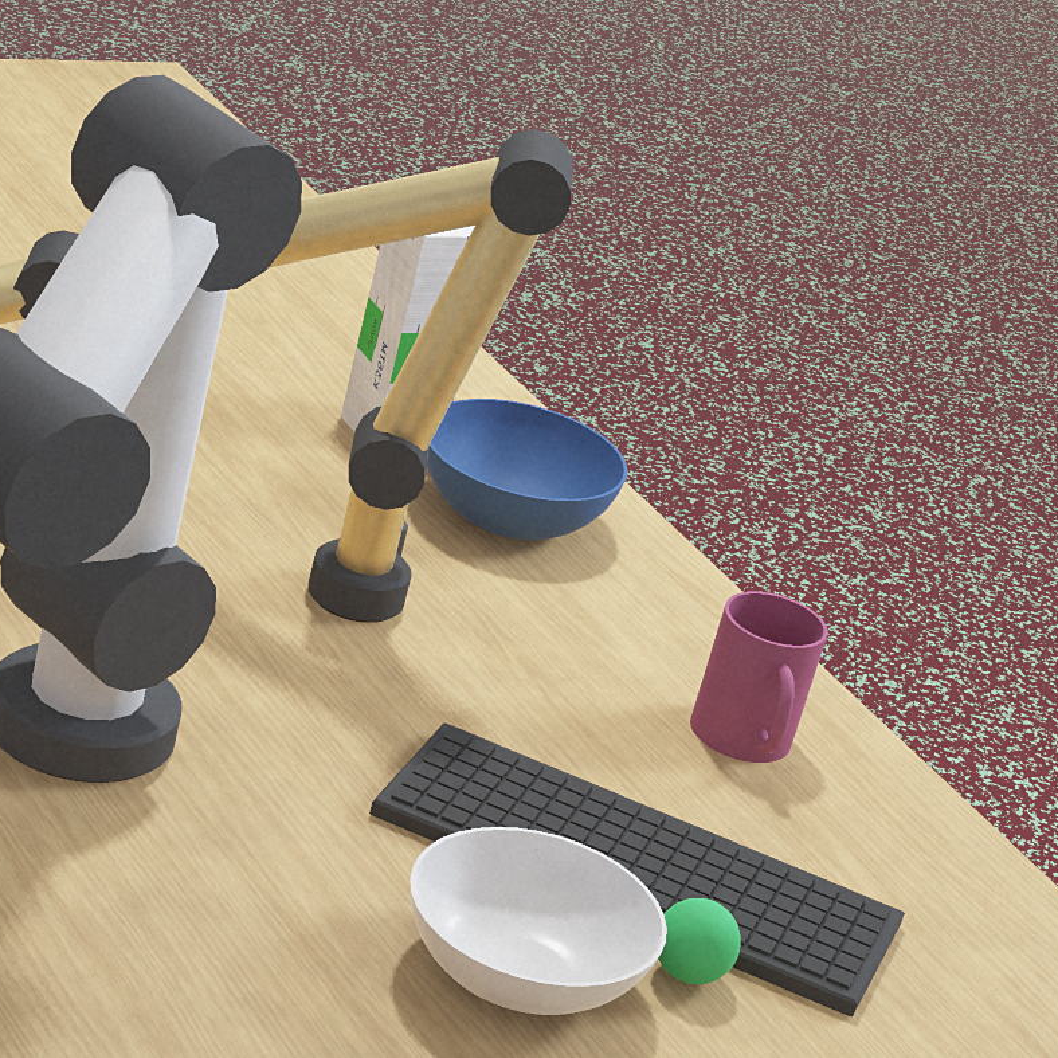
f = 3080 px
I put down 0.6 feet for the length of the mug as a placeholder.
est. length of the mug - 0.4 feet
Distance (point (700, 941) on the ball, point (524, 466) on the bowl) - 2.3 feet
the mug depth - 7.5 feet
